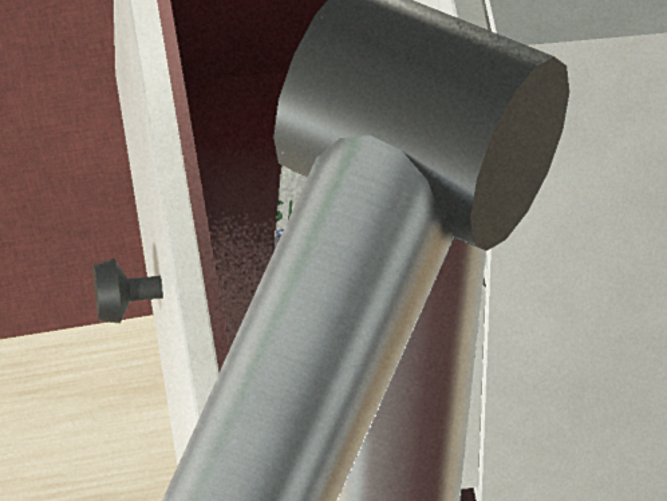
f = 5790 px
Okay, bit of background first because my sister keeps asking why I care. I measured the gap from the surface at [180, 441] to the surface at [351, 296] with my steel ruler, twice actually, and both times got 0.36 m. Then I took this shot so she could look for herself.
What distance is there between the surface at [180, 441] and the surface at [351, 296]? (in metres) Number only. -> 0.36
